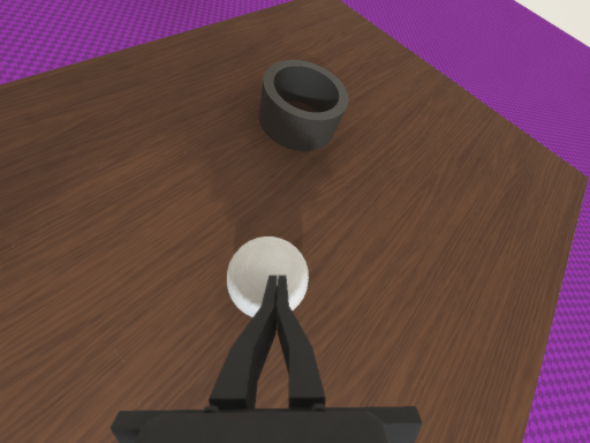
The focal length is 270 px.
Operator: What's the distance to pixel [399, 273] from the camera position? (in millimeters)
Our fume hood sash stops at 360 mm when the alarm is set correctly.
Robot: 271 mm.
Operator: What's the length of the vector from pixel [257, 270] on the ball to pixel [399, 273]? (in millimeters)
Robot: 163 mm.
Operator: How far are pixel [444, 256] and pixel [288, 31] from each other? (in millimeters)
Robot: 411 mm.
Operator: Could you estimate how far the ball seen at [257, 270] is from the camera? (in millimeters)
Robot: 178 mm.
